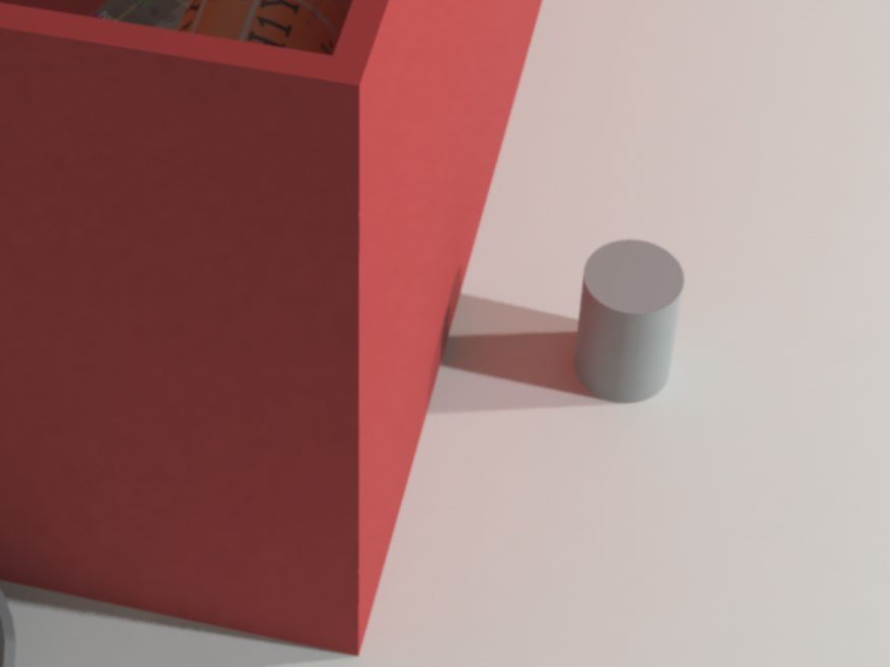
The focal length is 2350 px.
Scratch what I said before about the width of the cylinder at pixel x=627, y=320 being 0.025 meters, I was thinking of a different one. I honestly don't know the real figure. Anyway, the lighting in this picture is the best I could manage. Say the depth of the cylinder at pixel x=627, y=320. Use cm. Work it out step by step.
Actual size ≈ 2.9 cm
Endpoints: (579, 314), (676, 328)
Size in the image = √((676 − 579)² + (328 − 314)²) = 98 px
Distance = focal length × actual size ÷ size in the image = 2350 × 2.9 ÷ 98 = 69.5 cm
